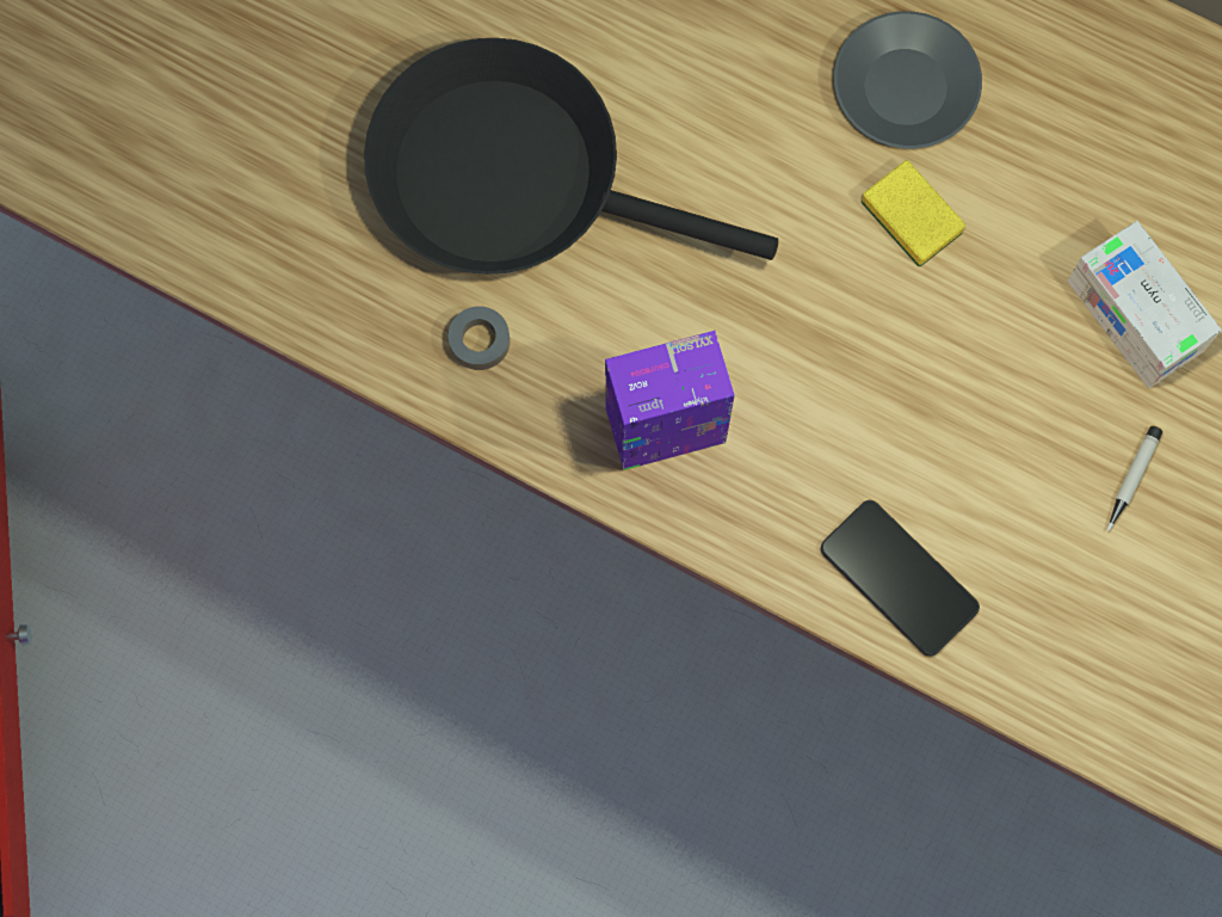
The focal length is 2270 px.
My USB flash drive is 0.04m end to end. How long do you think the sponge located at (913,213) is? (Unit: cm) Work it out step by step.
Depth ≈ 216.1 cm
Edges: (882, 178), (944, 247)
Size in pixels = √((944 - 882)² + (247 - 178)²) = 93 px
Actual size = depth × size in pixels / focal length = 216.1 × 93 / 2270 = 8.9 cm
